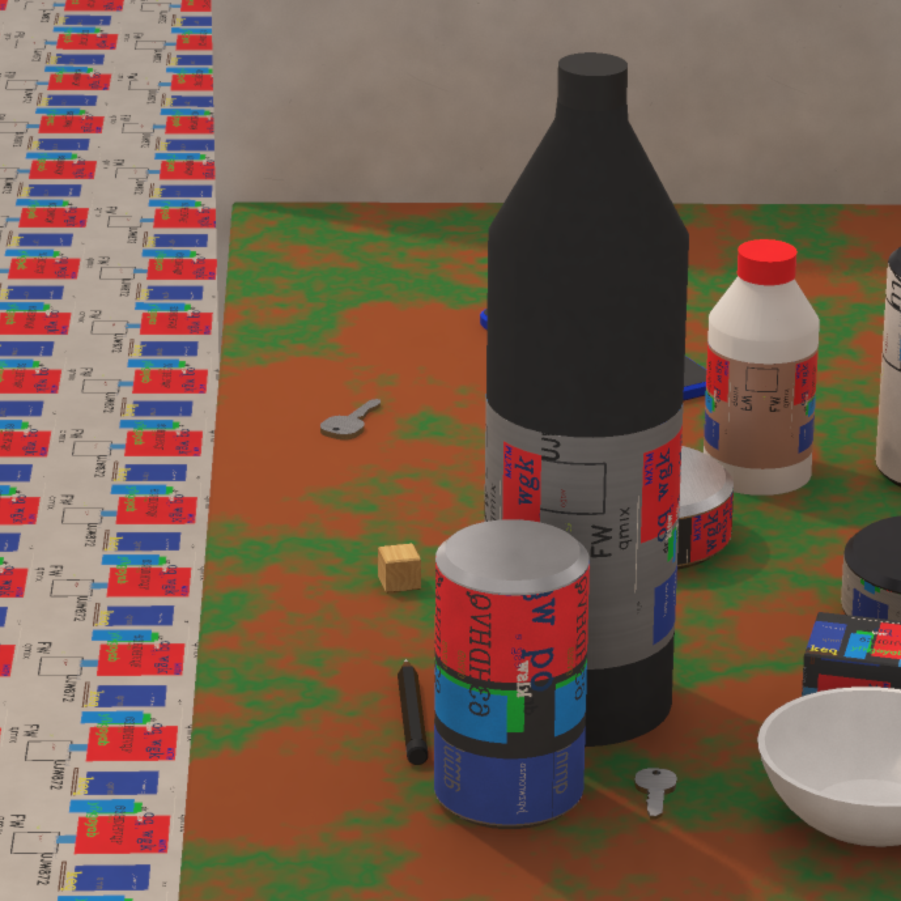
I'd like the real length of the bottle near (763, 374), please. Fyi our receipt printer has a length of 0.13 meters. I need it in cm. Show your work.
Depth: about 195.1 cm
Edges: (755, 494), (768, 240)
Span in the image = sqrt((768 - 755)^2 + (494 - 240)^2) = 254 px
Focal length: about 3800 px
Actual span = depth * span in the image / focal length = 195.1 * 254 / 3800 = 13.0 cm
